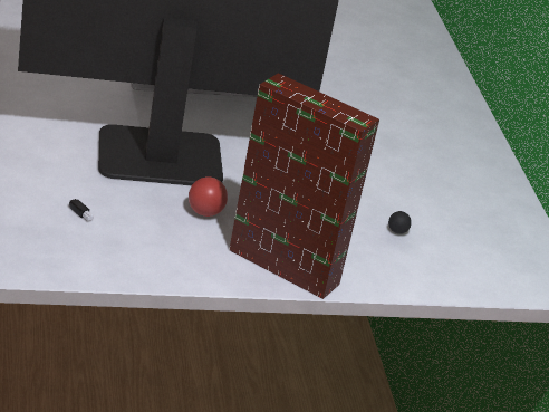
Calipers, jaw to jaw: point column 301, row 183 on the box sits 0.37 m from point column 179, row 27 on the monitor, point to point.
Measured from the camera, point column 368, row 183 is 2.5 m away.
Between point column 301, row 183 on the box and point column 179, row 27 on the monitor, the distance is 0.37 m.
